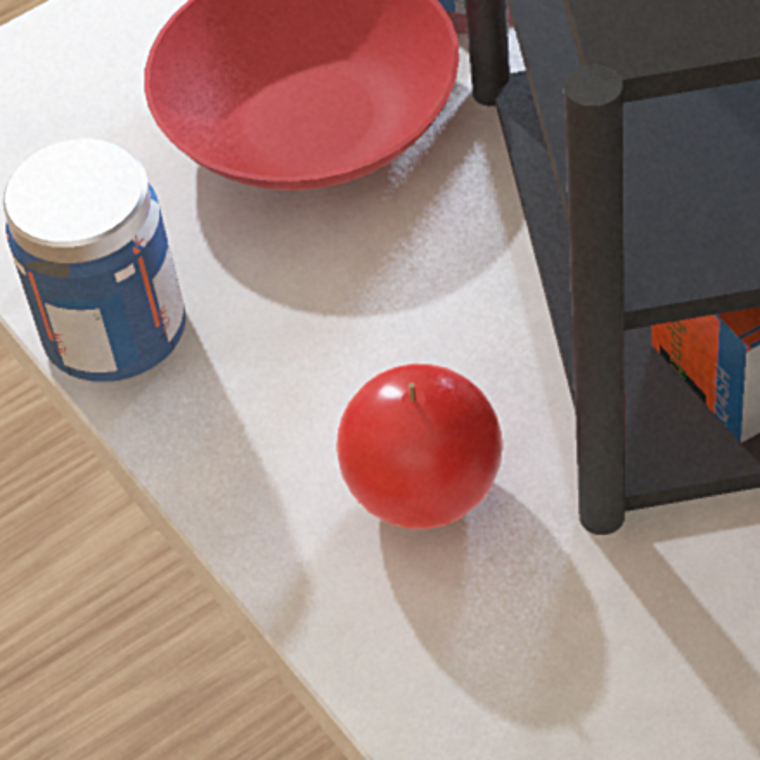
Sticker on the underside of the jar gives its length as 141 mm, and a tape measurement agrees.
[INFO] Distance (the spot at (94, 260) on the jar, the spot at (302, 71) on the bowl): 279 mm
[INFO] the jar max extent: 141 mm
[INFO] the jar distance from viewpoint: 1238 mm
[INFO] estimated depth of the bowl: 1458 mm
